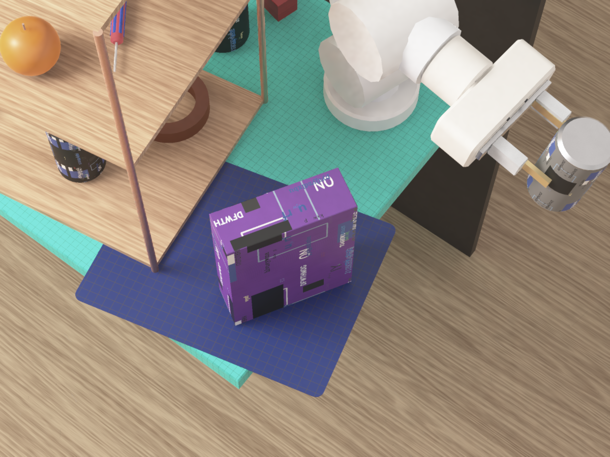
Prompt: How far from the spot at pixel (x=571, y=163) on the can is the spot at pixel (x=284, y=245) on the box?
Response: ~35 cm

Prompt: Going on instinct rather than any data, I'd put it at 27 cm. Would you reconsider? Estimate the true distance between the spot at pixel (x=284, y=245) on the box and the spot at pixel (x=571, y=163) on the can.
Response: ~35 cm

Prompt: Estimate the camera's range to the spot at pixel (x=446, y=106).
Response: ~176 cm

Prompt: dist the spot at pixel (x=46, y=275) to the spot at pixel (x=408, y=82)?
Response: ~101 cm

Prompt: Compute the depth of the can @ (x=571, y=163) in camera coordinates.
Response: ~134 cm

